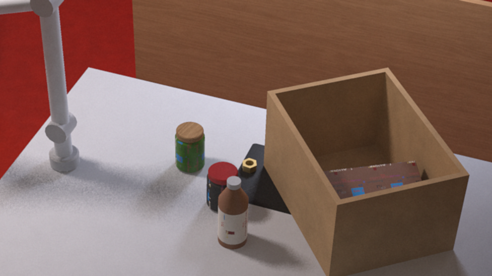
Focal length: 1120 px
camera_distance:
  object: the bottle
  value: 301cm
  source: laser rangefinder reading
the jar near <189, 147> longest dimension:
15cm
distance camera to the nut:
335cm
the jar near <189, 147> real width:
9cm
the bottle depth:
301cm
